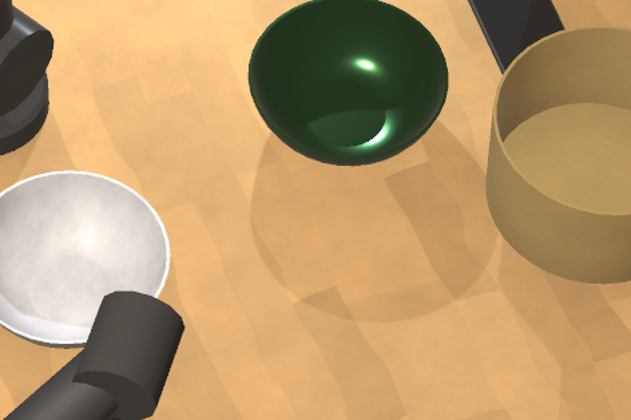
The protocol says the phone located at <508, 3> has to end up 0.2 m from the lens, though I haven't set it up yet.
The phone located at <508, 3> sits 3 m from the camera.
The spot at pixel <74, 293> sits 2.8 m from the camera.
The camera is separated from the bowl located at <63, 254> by 2.8 m.
